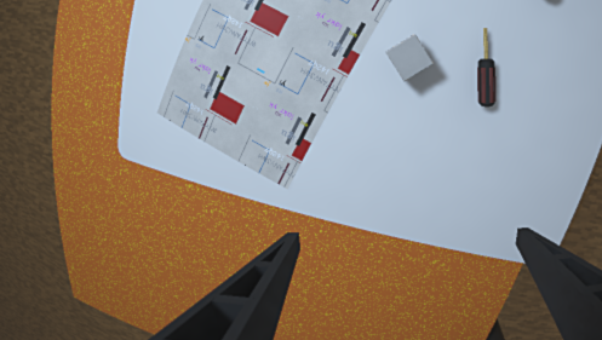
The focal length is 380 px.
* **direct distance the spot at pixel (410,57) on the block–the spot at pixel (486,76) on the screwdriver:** 0.094 m.
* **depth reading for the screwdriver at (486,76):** 0.382 m.
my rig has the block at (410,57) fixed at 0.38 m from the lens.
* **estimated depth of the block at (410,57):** 0.38 m.
